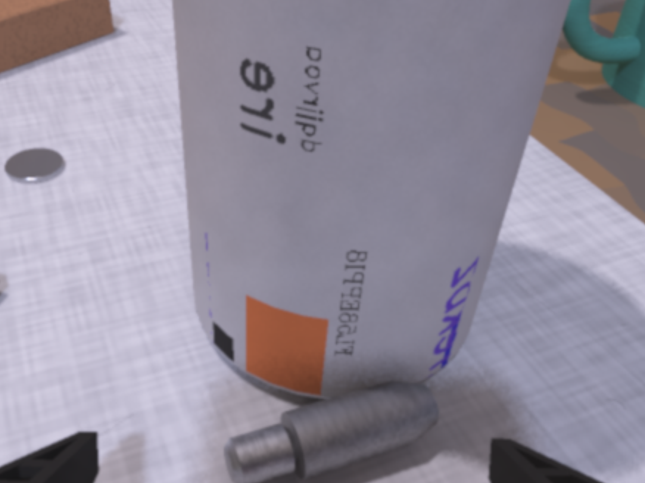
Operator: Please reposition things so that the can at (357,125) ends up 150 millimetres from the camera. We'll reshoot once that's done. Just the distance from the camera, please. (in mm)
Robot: It's roughly 113 millimetres from the lens.
